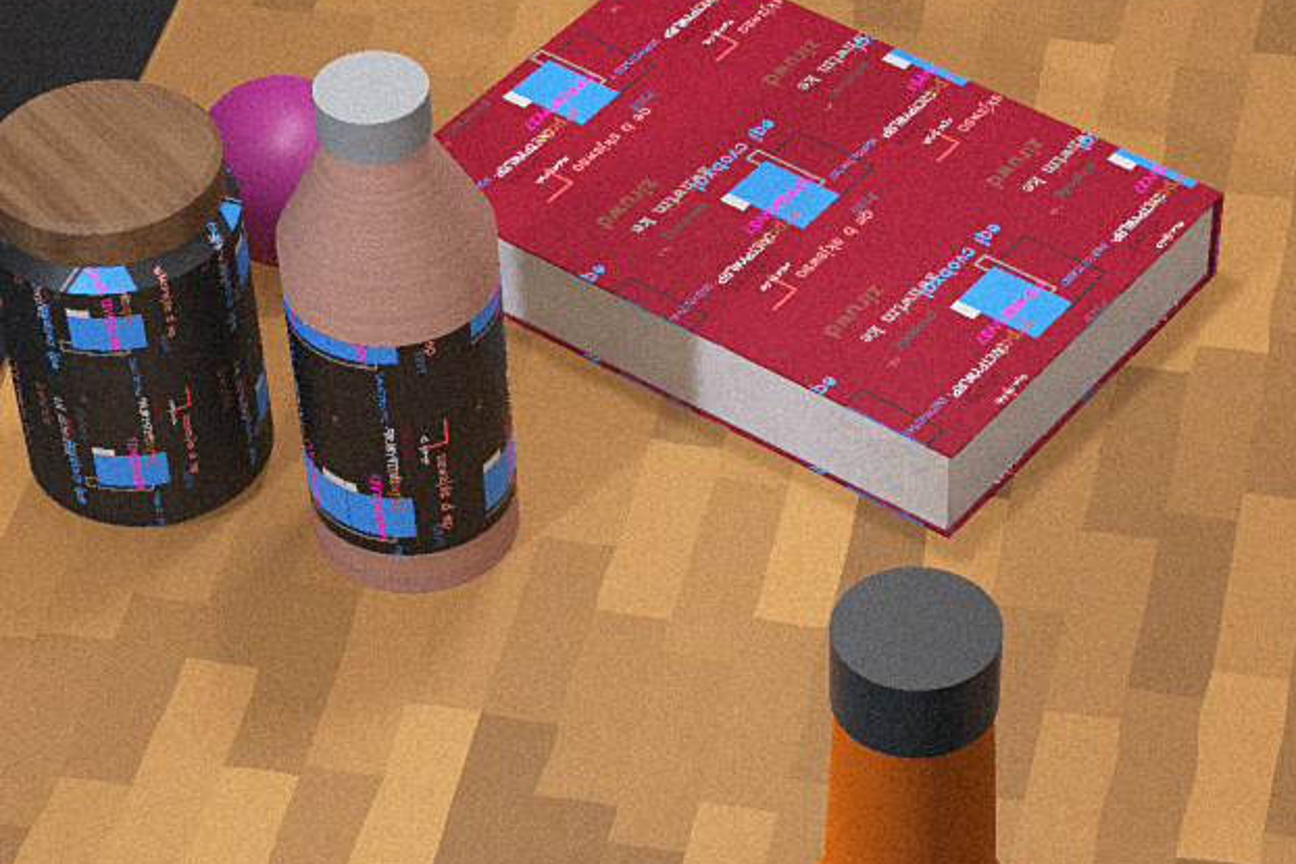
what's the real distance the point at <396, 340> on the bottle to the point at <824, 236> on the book about 173 millimeters
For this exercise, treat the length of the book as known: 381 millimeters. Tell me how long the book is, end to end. 381 millimeters
